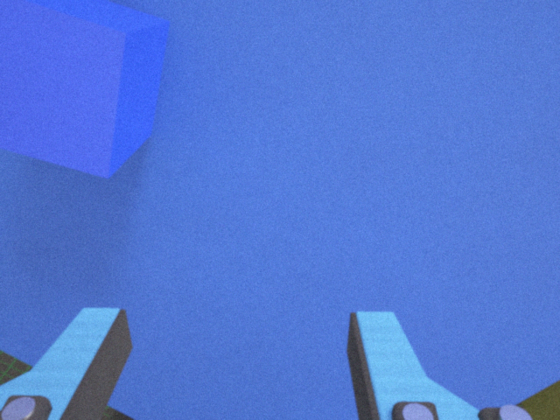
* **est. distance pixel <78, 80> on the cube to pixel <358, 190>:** 115 mm
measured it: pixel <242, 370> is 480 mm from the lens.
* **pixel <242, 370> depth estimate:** 480 mm
